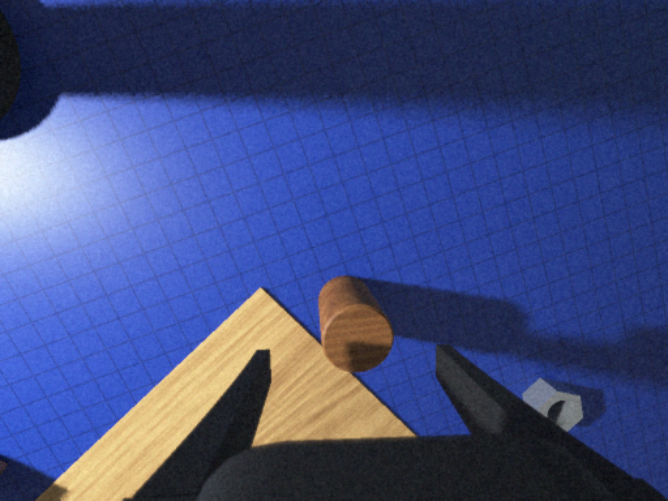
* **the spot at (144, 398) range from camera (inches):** 8.1
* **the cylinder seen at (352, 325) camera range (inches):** 5.8
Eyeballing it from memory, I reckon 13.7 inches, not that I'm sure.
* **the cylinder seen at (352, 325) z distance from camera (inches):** 5.8
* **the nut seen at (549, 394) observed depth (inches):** 8.5
